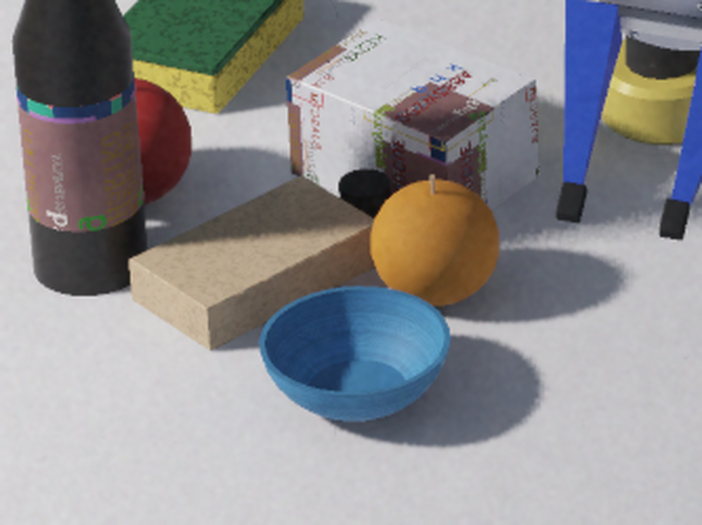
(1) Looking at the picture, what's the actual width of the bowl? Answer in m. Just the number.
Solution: 0.09
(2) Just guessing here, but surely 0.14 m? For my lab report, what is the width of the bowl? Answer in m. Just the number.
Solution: 0.09
